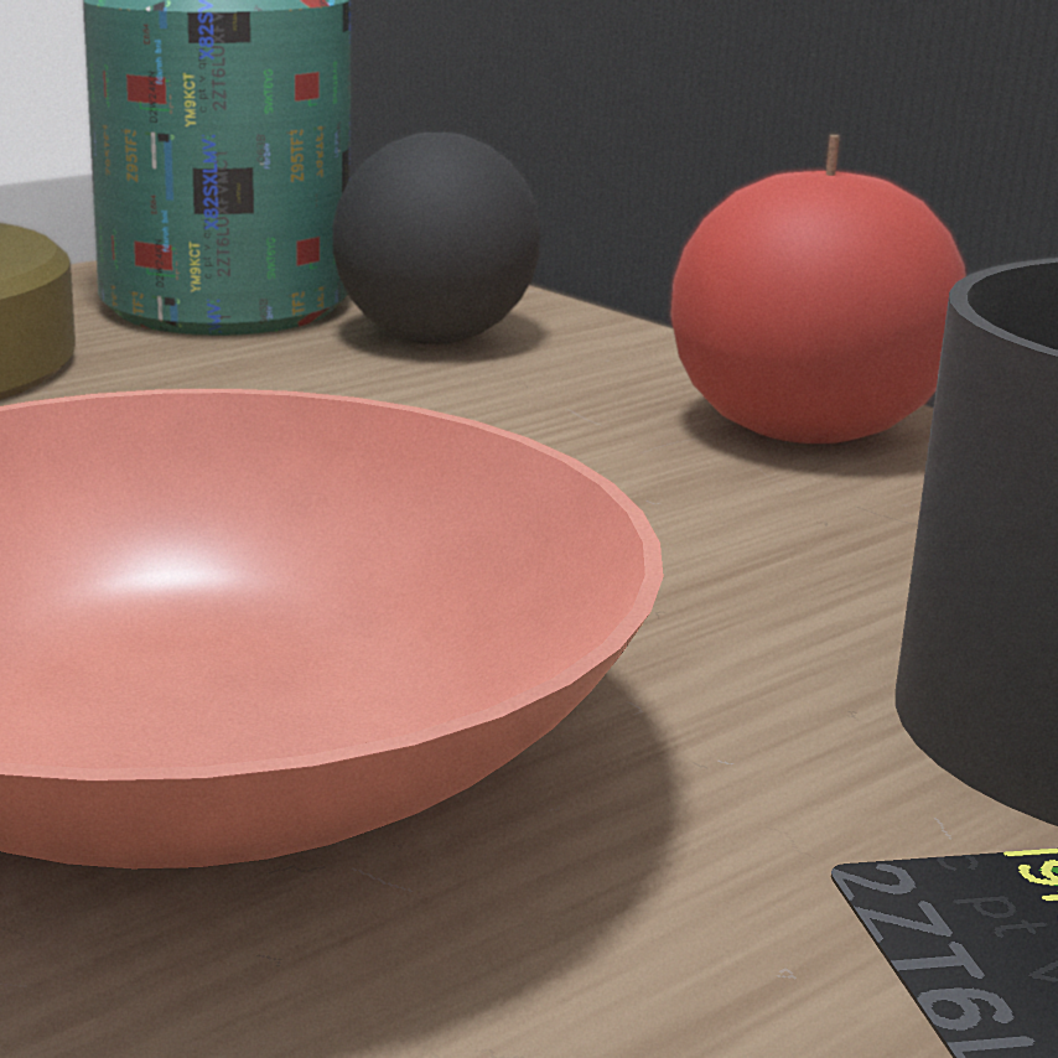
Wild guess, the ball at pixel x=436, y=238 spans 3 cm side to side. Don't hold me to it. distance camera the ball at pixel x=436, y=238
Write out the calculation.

Real size ≈ 6.4 cm
Edge pixels: (332, 238), (539, 238)
Size in pixels = 539 − 332 = 207 px
Focal length ≈ 1730 px
Depth = focal length × real size ÷ size in pixels = 1730 × 6.4 ÷ 207 = 53.5 cm
